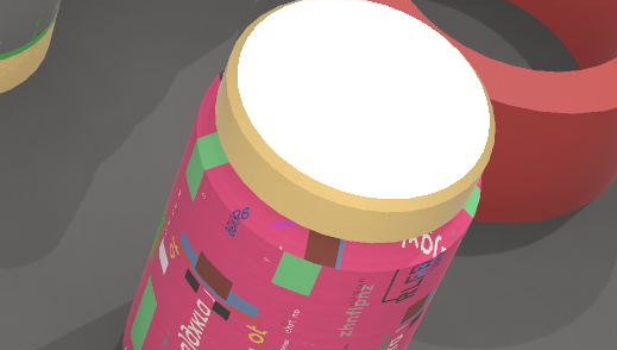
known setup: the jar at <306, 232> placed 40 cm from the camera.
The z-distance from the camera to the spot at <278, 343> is 41.9 cm.
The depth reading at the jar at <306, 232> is 40 cm.
